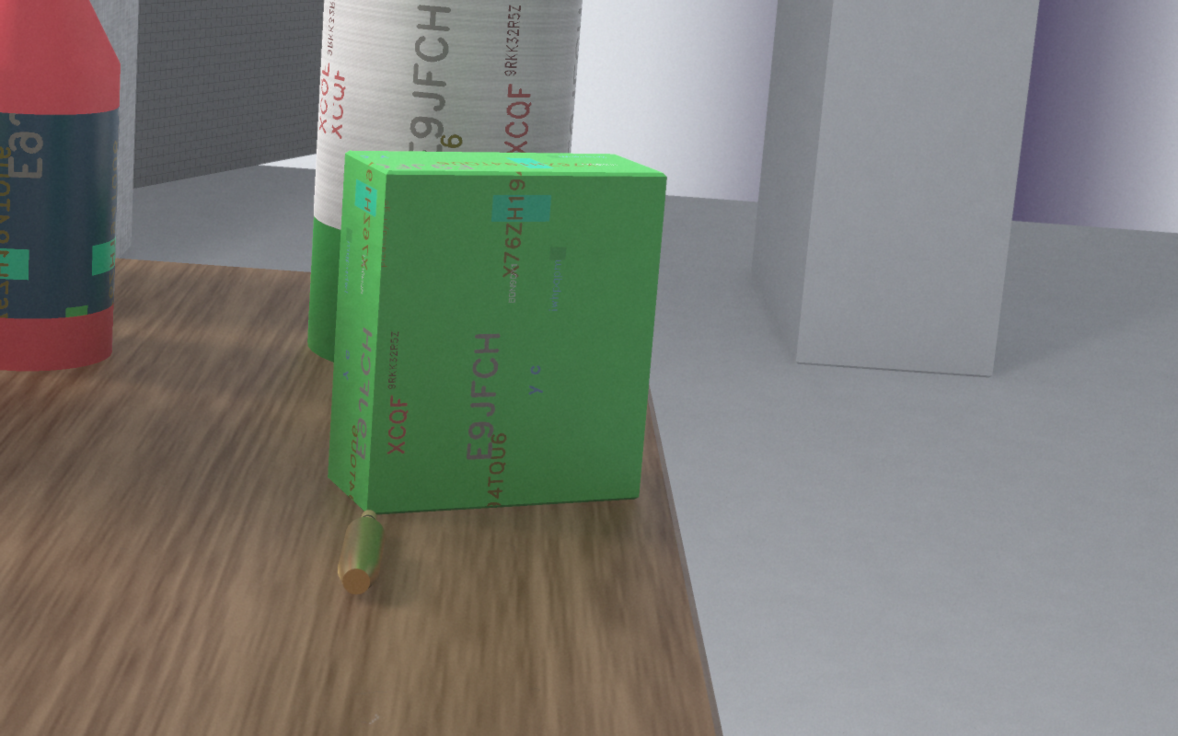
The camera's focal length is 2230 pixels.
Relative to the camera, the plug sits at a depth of 0.47 meters.
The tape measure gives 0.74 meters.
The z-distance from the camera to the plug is 0.74 meters.
